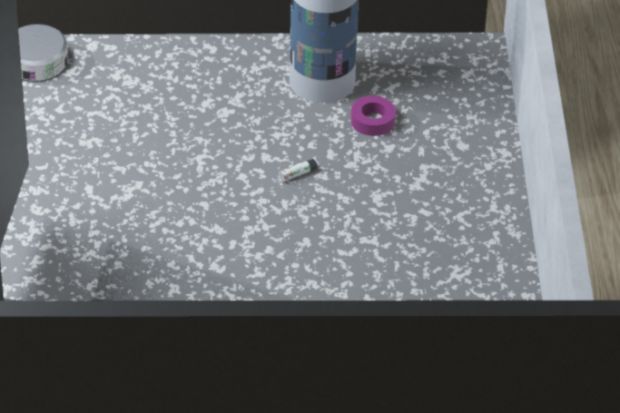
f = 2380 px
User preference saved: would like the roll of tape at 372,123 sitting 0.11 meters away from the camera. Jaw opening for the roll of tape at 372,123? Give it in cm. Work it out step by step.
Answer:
Depth ≈ 311.5 cm
Endpoints: (350, 115), (395, 115)
Size in the image = 395 − 350 = 45 px
Real size = depth × size in the image / focal length = 311.5 × 45 / 2380 = 5.9 cm
